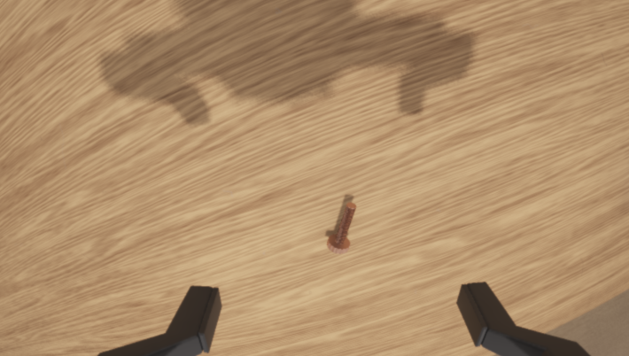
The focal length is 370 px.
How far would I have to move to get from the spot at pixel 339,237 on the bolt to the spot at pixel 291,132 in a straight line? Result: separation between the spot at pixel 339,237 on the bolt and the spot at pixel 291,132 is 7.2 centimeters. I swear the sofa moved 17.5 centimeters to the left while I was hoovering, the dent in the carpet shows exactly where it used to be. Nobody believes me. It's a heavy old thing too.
7.2 centimeters

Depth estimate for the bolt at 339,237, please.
around 22.2 centimeters

